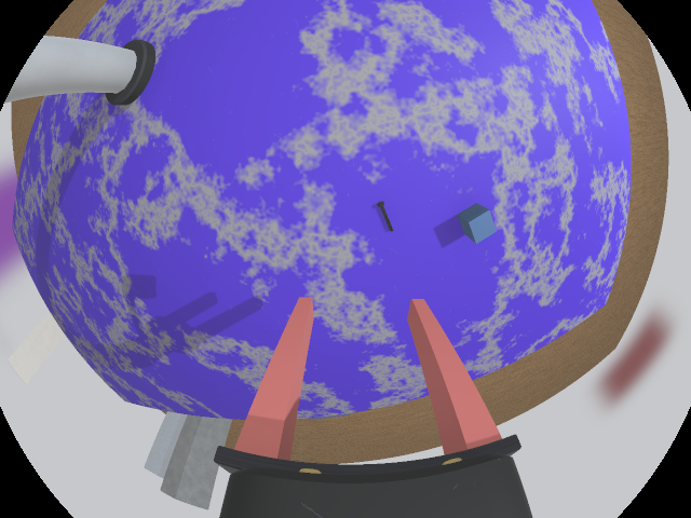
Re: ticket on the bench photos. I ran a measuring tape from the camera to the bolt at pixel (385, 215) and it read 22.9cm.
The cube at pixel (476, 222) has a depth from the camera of 20.8cm.
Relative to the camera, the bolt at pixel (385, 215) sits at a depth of 22.9cm.
